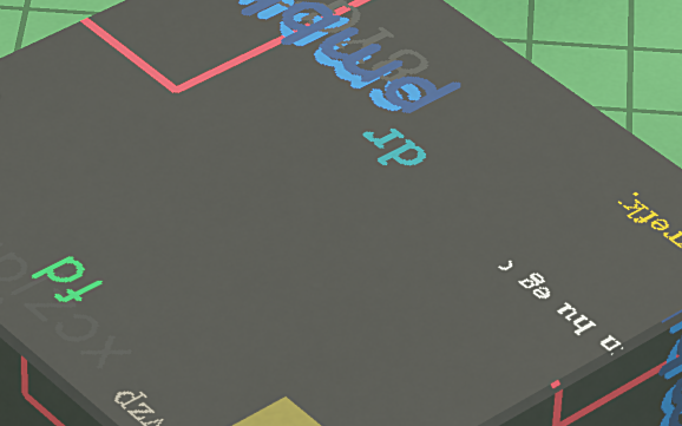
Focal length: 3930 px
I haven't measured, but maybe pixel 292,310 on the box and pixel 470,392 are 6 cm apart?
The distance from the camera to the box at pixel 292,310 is 43 cm.
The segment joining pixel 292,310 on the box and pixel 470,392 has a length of 2 cm.
